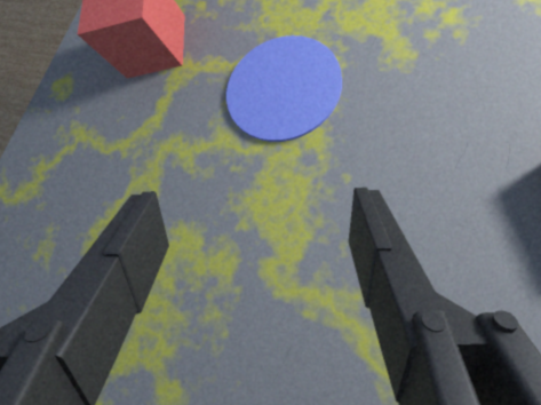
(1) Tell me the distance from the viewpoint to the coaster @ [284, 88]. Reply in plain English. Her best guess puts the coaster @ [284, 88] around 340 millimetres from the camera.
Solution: Approximately 287 millimetres.
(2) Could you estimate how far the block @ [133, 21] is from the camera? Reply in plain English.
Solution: I'd say 278 millimetres.
